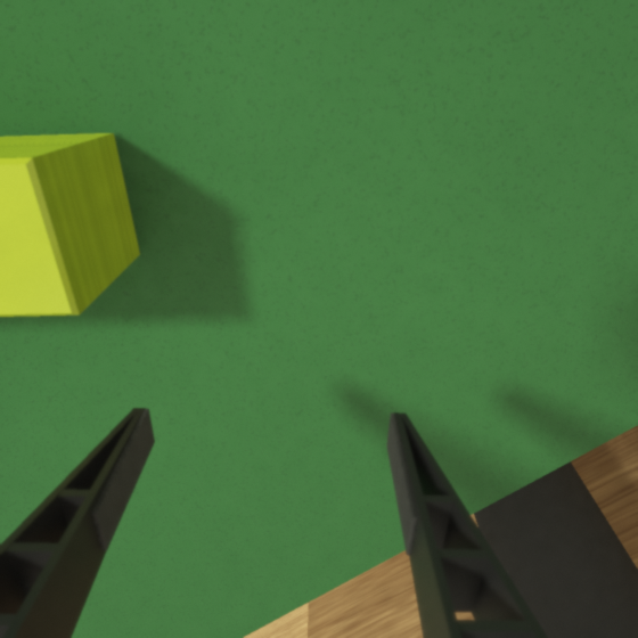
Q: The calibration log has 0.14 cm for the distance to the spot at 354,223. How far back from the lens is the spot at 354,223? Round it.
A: I think there's been a mix-up: it looks like 16 cm, not 0.14 cm.
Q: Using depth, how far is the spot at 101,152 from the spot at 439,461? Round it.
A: approx. 18 cm
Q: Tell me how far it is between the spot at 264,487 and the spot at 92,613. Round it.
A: approx. 14 cm
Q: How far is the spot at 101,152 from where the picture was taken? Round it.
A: approx. 14 cm
